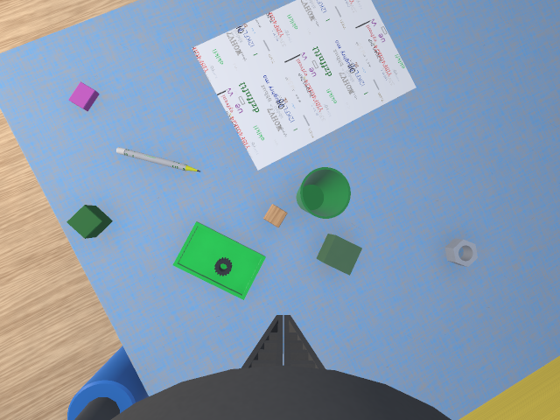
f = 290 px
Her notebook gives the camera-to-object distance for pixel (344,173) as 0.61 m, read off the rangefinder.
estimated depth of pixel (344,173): 0.61 m
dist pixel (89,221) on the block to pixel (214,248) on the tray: 0.22 m
